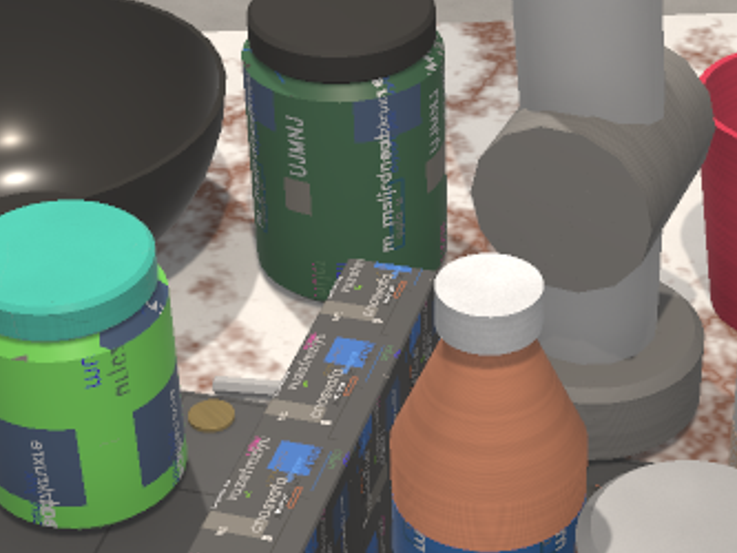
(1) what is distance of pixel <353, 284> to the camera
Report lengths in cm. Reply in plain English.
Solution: Along the camera's viewing axis, pixel <353, 284> is 72.3 centimeters out.
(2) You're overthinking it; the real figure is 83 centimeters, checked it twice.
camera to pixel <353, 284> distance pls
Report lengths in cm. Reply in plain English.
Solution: The distance between the lens and pixel <353, 284> is 83 centimeters.
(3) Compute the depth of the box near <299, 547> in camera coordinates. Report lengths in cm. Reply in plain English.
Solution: The distance between the lens and the box near <299, 547> is 70.5 centimeters.
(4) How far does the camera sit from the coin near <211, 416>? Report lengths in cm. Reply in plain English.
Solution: Measured from the camera, the coin near <211, 416> is 92.8 centimeters away.
